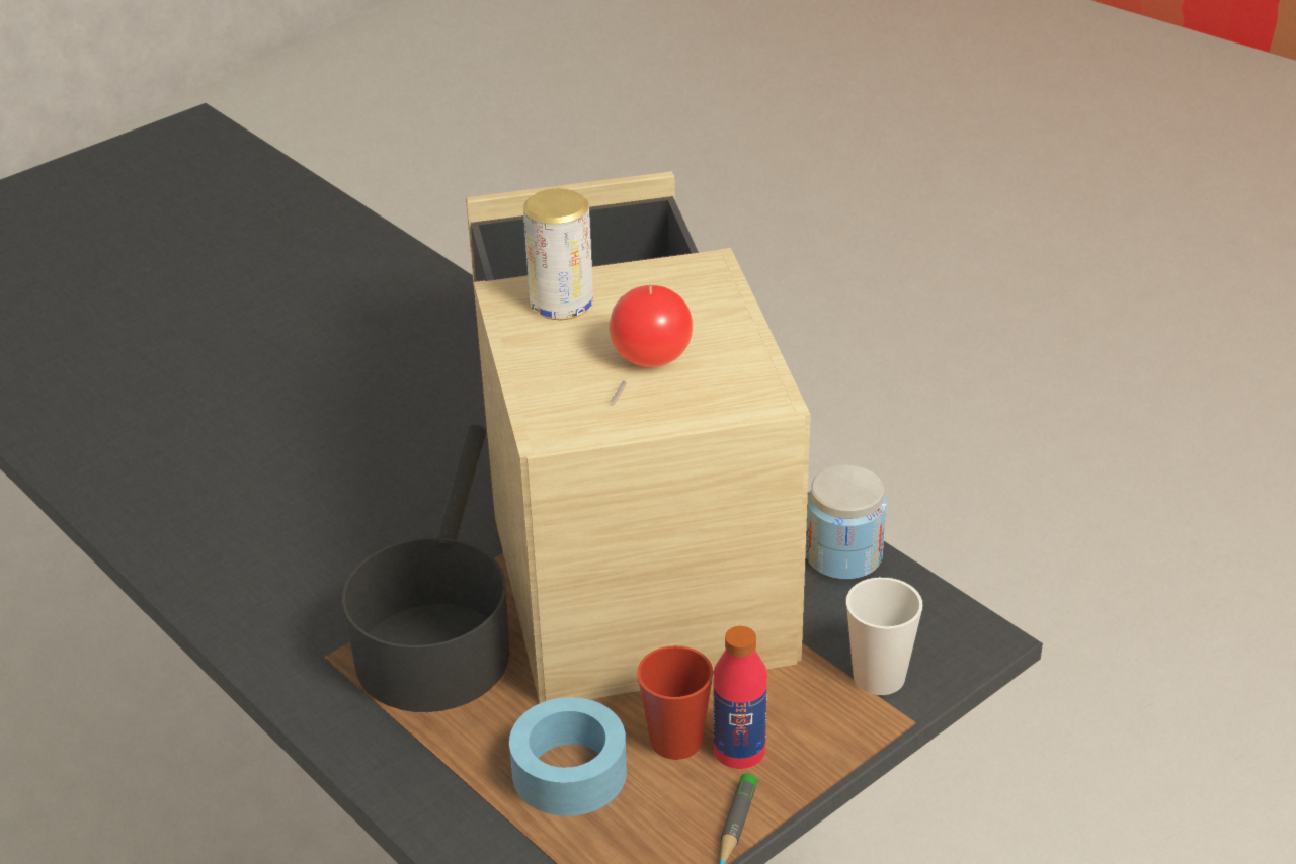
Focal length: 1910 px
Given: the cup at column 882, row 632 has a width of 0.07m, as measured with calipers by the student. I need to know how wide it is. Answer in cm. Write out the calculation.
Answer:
Actual size ≈ 7.0 cm, as given
No estimate is needed, so the answer is 7.0 cm.
